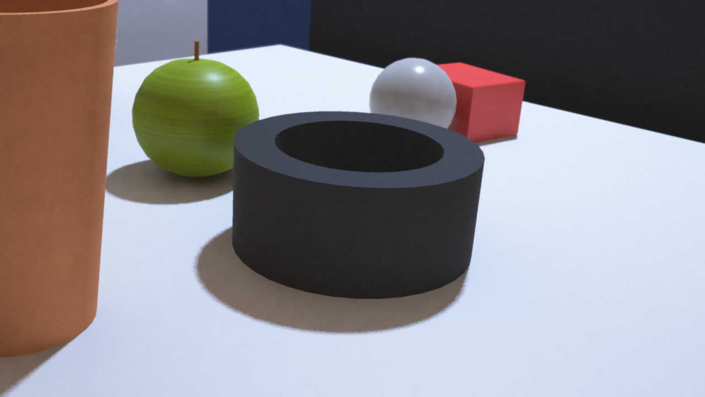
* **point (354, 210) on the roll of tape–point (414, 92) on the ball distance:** 197mm
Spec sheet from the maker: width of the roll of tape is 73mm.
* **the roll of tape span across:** 73mm
